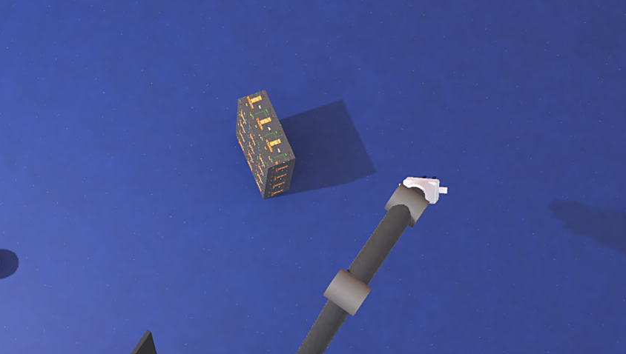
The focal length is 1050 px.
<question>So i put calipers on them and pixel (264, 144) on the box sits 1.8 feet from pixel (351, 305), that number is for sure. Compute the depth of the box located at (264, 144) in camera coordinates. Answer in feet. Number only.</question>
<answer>7</answer>
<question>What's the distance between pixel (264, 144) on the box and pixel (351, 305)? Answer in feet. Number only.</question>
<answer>1.8</answer>
